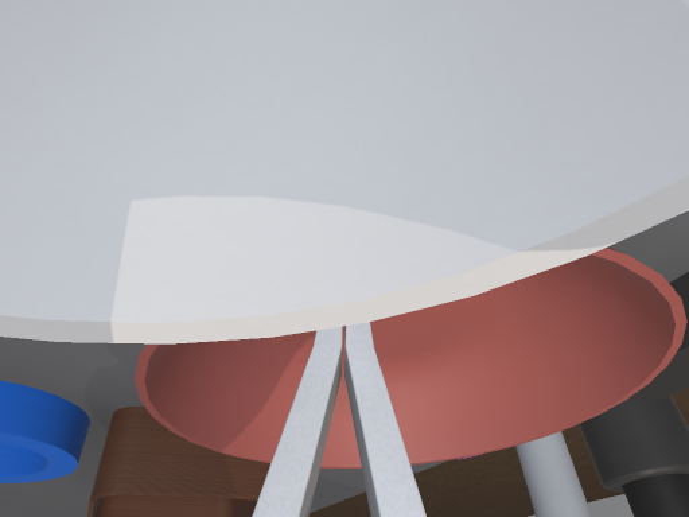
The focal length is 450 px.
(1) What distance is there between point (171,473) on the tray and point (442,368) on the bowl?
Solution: 0.158 m
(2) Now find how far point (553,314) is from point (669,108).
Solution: 0.172 m
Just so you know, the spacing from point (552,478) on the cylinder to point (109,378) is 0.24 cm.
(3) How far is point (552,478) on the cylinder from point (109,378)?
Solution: About 0.244 m, going by the photo. Is 0.24 cm a typo?
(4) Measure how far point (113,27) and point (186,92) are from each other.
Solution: 0.011 m
